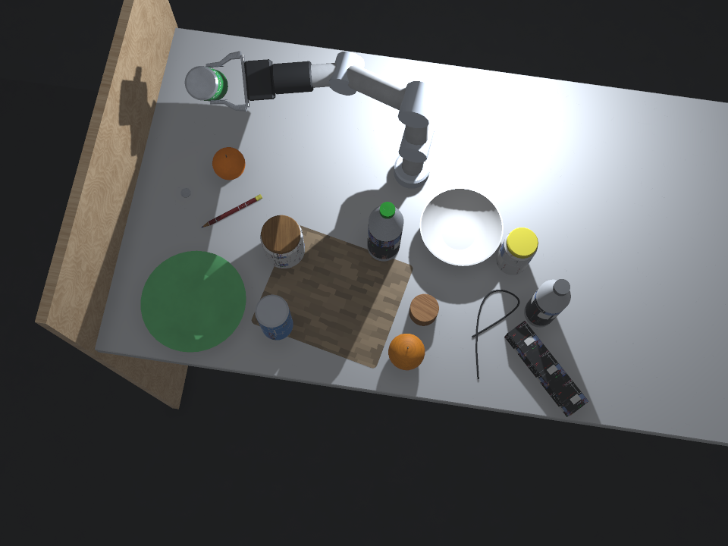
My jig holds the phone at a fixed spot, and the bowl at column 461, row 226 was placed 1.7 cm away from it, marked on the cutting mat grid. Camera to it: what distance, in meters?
I think there's been a mix-up: it looks like 1.74 metres, not 1.7 cm.
